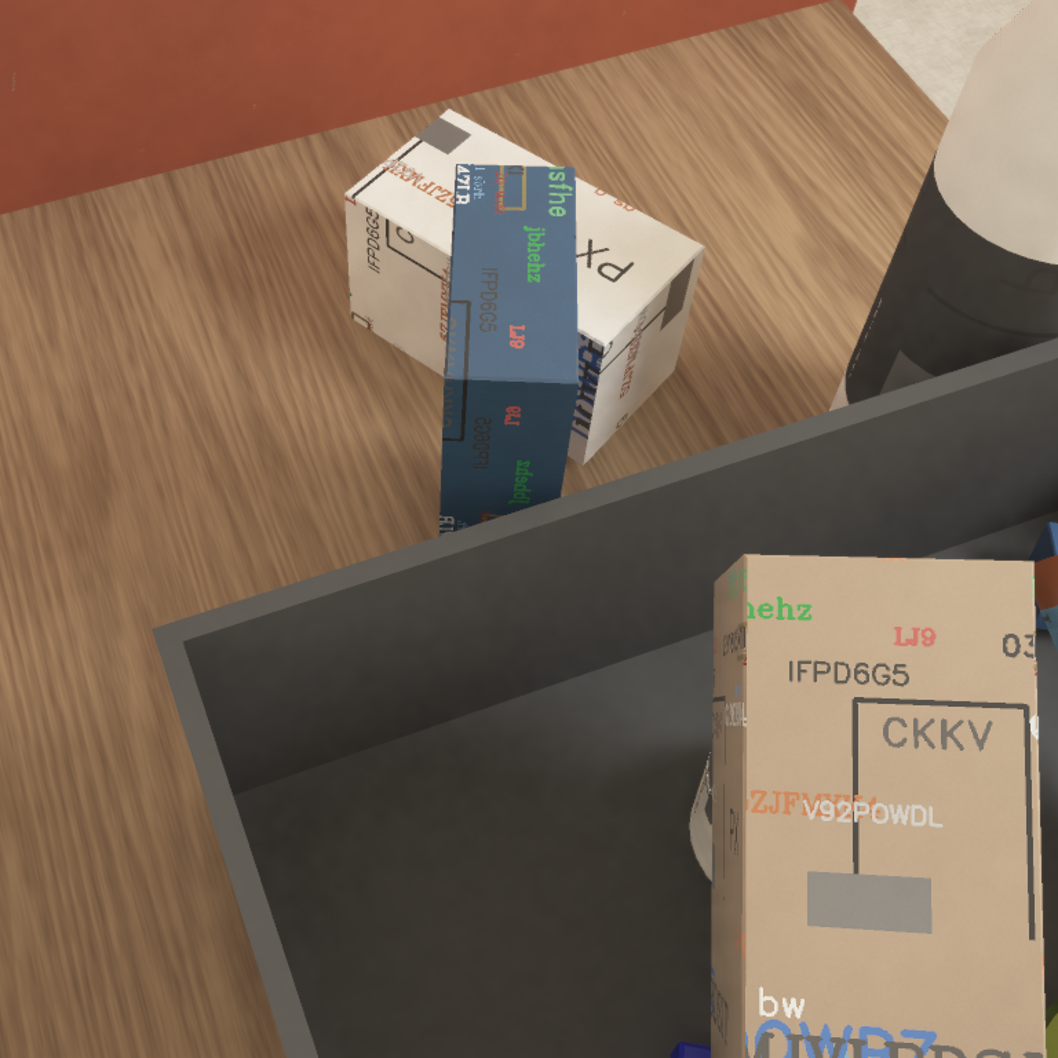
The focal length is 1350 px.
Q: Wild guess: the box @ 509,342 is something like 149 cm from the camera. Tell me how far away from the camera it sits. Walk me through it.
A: Physical size: about 10.9 cm
Opposite edges: (506, 513), (518, 165)
Size in the image = sqrt((518 - 506)^2 + (513 - 165)^2) = 348 px
Distance = focal length * physical size / size in the image = 1350 * 10.9 / 348 = 42.3 cm
